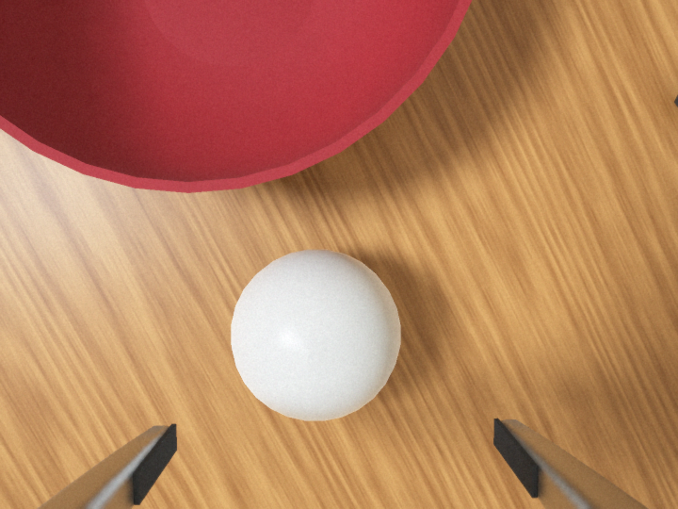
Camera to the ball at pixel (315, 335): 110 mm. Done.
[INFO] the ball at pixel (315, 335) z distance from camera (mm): 110
